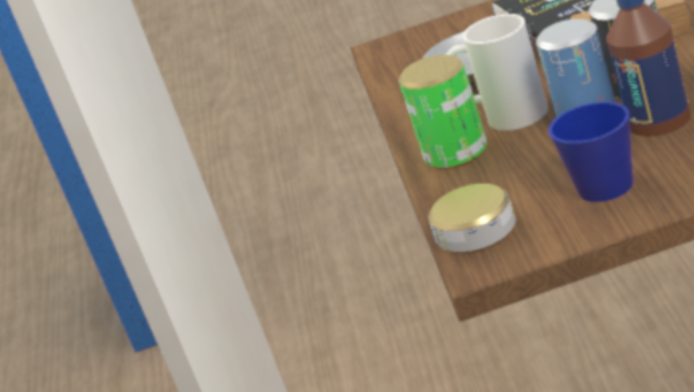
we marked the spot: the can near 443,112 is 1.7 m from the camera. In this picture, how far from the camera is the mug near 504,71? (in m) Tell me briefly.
1.74 m from the camera.
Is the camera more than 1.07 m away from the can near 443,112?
yes
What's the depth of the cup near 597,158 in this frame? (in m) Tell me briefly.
Depth: 1.54 m.
